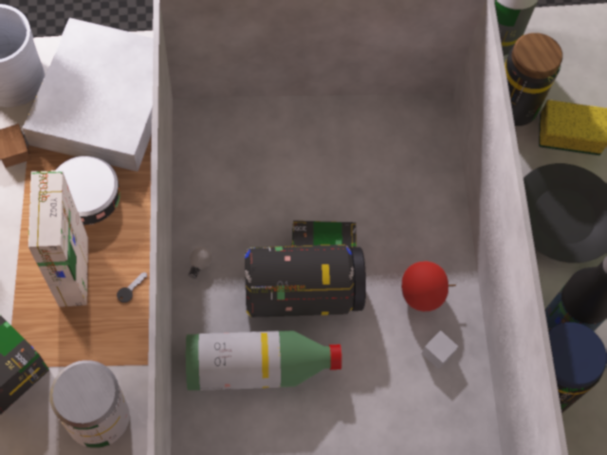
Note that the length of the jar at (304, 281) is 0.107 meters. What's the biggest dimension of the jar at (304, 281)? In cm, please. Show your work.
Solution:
Real size ≈ 10.7 cm (given)
No estimate is needed, so the answer is 10.7 cm.
